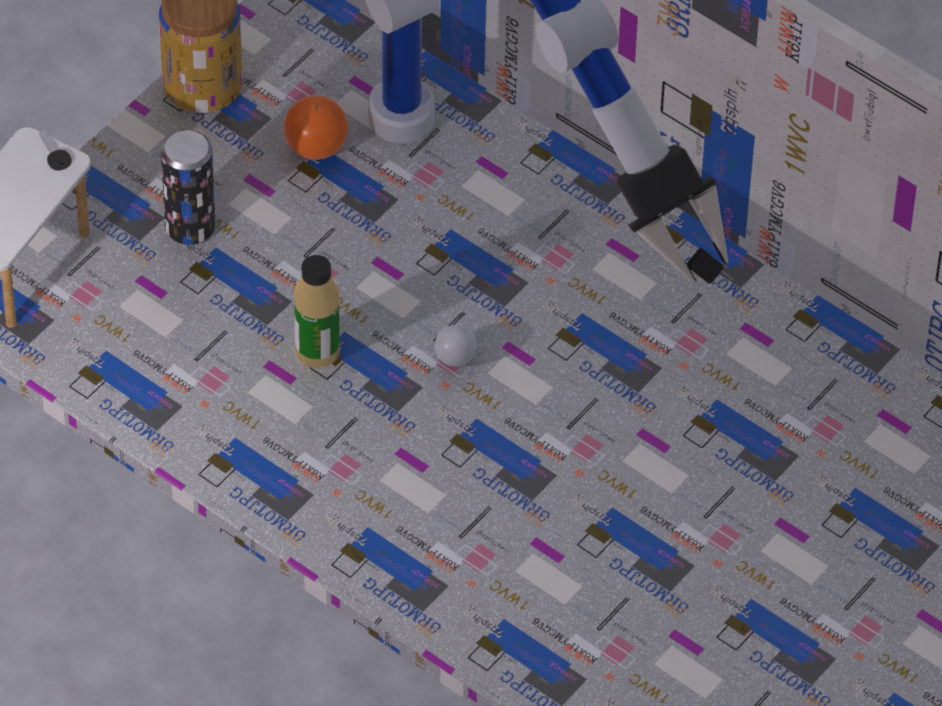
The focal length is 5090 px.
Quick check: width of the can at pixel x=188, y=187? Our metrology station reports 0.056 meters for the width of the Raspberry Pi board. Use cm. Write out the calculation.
Distance ≈ 527.3 cm
Endpoints: (163, 188), (213, 186)
Apparent span = √((213 - 163)² + (188 - 186)²) = 50 px
Physical span = distance × apparent span / focal length = 527.3 × 50 / 5090 = 5.2 cm
